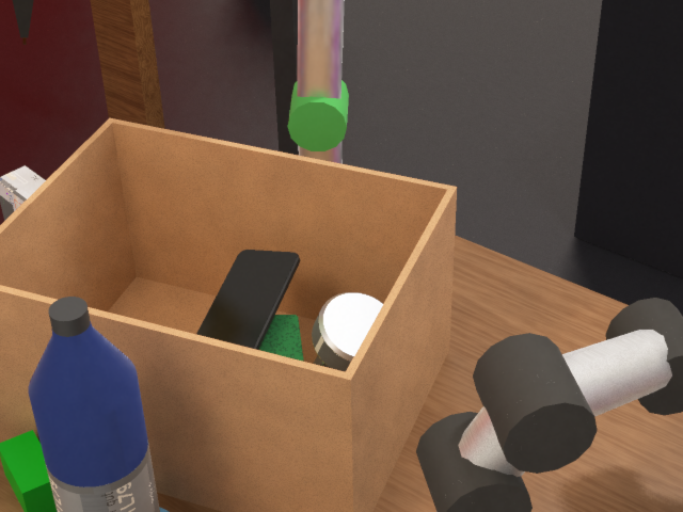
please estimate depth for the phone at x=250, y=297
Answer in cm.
123.5
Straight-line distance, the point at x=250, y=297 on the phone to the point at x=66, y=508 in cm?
29.6
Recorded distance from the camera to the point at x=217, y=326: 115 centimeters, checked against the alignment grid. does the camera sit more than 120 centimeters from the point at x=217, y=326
no
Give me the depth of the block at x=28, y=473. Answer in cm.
111.3
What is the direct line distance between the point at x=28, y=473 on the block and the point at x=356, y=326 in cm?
32.9
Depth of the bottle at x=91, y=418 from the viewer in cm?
91.6
